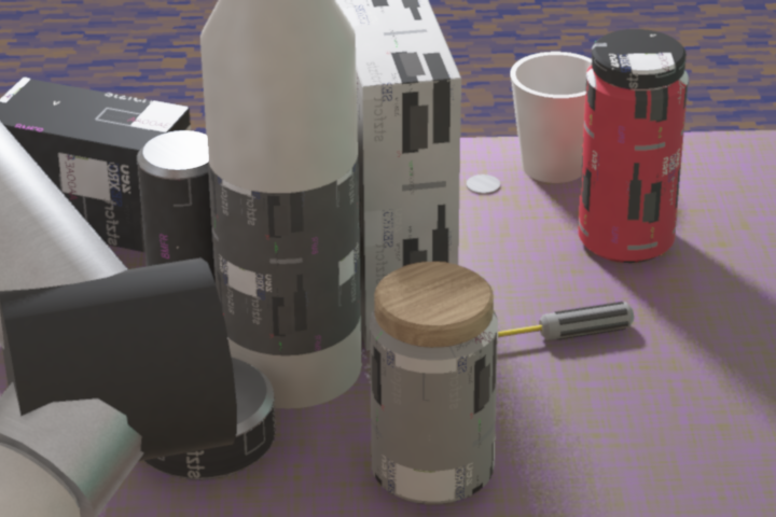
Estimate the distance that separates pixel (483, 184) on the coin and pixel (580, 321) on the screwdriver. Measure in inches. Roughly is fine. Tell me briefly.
About 8 inches.
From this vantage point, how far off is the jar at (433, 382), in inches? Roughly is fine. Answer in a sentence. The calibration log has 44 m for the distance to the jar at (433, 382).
It looks closer to 44 inches, so I'd double-check that 44 m.
